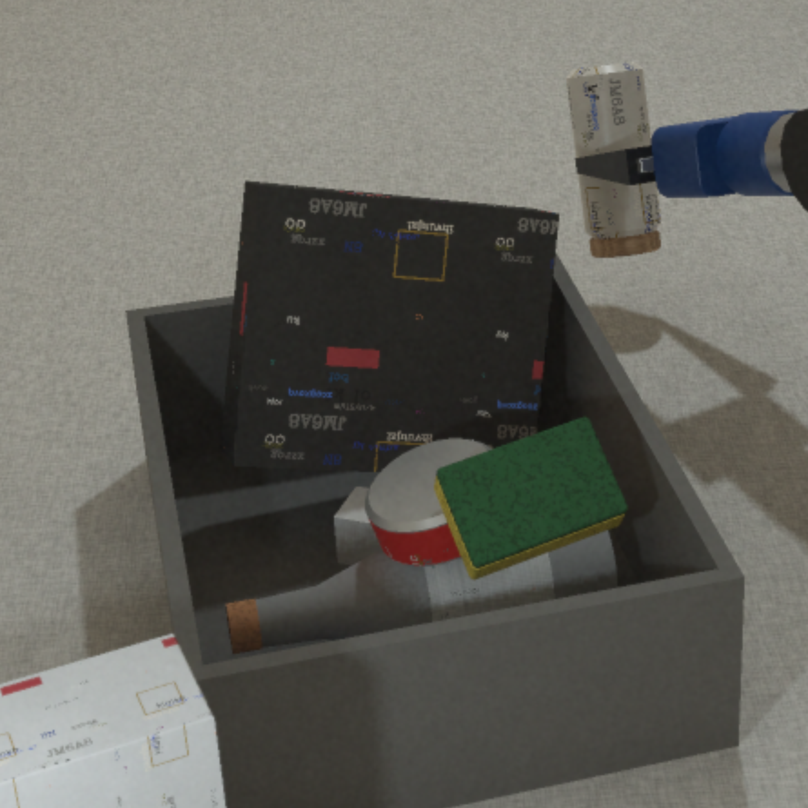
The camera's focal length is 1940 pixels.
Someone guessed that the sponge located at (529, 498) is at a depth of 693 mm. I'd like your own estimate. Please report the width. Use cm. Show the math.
Depth ≈ 111.0 cm
Endpoints: (510, 443), (550, 550)
Size in pixels = √((550 − 510)² + (550 − 443)²) = 114 px
Actual size = depth × size in pixels / focal length = 111.0 × 114 / 1940 = 6.5 cm
